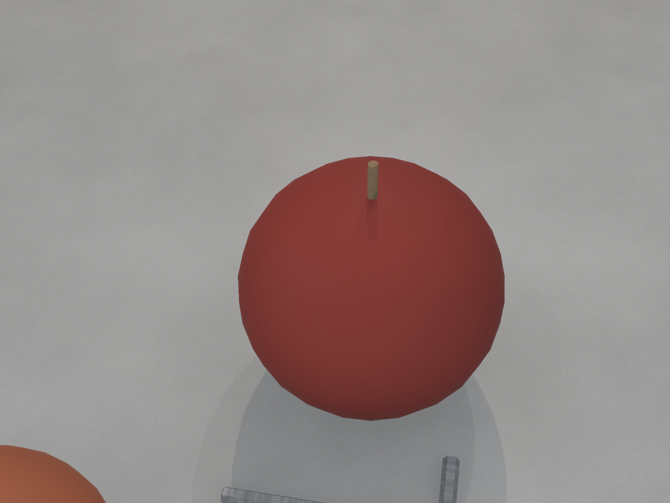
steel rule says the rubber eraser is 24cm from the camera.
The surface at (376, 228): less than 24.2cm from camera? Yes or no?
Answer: Yes
